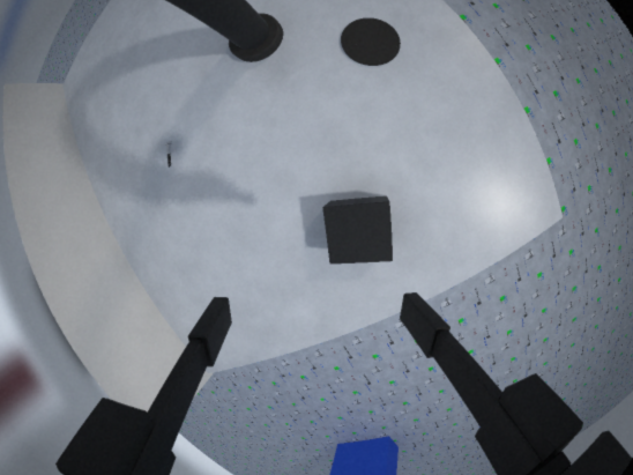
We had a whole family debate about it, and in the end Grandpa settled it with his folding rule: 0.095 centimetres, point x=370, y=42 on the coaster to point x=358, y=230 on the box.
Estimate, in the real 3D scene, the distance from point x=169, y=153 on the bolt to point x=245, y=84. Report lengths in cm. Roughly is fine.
About 19 centimetres
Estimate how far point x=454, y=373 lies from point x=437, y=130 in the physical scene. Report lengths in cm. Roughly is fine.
About 32 centimetres
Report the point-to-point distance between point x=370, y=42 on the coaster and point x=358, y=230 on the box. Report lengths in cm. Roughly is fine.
I think there's been a mix-up: it looks like 27 centimetres, not 0.095 centimetres.
